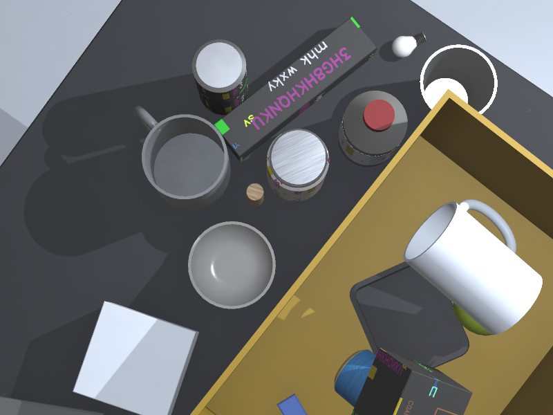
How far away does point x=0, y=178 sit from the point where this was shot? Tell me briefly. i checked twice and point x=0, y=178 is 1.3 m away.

The camera is 1.3 m from point x=0, y=178.

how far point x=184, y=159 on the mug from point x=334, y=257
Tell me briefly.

I get 0.2 m.

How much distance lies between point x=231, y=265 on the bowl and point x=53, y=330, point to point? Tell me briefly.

It comes to 0.2 m.

